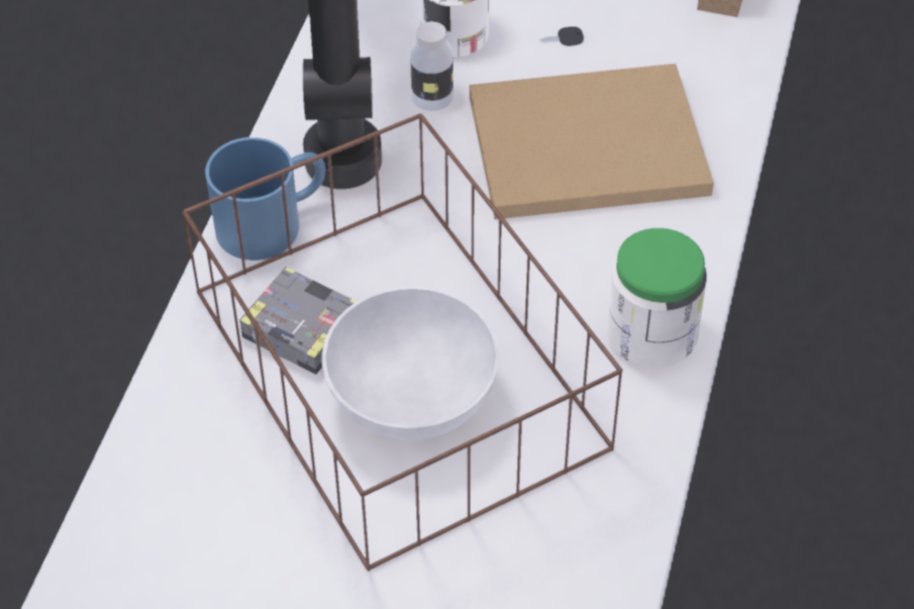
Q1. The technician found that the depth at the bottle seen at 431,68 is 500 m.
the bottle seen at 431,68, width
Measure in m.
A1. ~0.04 m

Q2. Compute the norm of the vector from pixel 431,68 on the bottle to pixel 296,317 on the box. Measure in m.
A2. ~0.32 m

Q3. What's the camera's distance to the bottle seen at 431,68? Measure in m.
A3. That 500 m doesn't fit this picture. I'd estimate 1.88 m.

